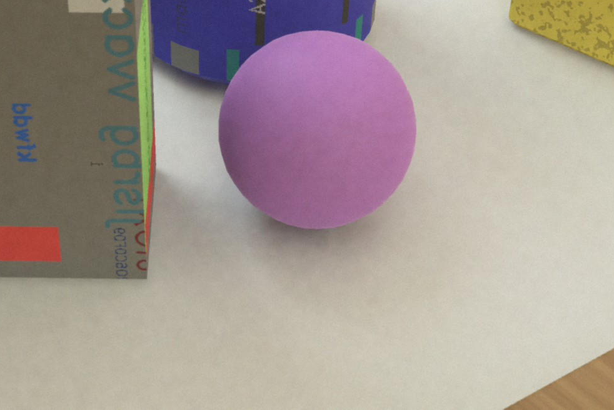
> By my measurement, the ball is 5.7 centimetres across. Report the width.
5.7 centimetres wide.
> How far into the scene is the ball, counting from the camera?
40 centimetres.
